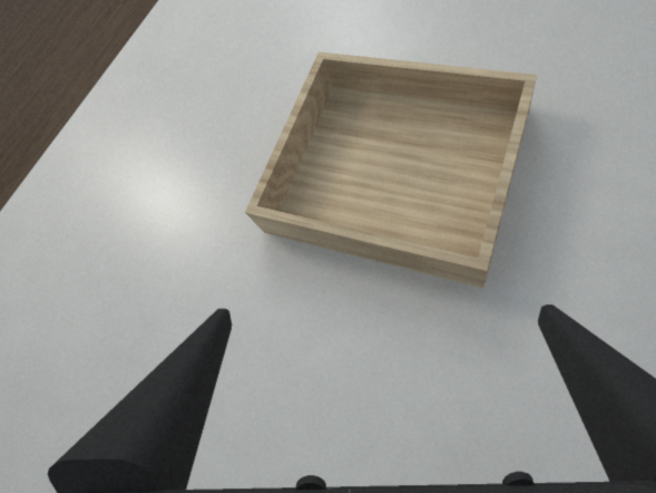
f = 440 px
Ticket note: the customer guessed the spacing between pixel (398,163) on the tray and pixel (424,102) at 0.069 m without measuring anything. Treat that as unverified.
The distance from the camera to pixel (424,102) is 0.364 m.
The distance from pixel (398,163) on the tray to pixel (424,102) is 0.062 m.
